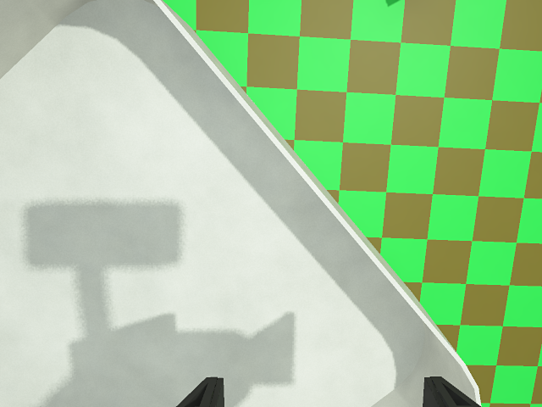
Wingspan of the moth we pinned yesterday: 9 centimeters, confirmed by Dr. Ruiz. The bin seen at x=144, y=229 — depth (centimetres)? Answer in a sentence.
The depth of the bin seen at x=144, y=229 is 27.9 centimeters.
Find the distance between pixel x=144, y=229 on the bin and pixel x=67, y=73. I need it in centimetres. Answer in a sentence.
In the real scene, pixel x=144, y=229 on the bin and pixel x=67, y=73 are separated by 10 centimeters, point to point.
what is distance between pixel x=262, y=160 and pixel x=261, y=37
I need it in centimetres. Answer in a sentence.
As the crow flies, pixel x=262, y=160 to pixel x=261, y=37 is 7.1 centimeters.
